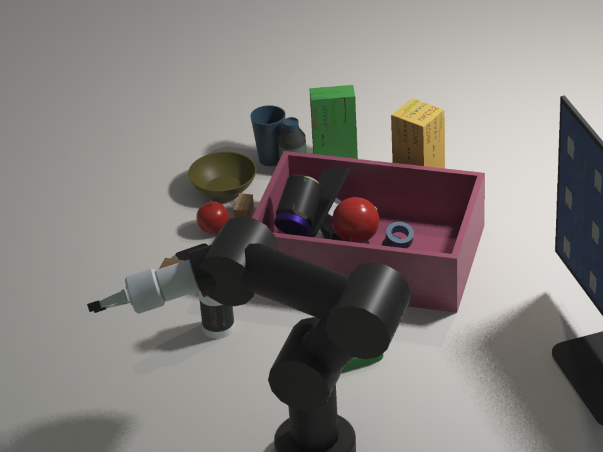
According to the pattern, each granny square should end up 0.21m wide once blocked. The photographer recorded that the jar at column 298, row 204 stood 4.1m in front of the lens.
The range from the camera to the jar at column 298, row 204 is 4.1m.
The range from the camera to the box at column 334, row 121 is 4.4m.
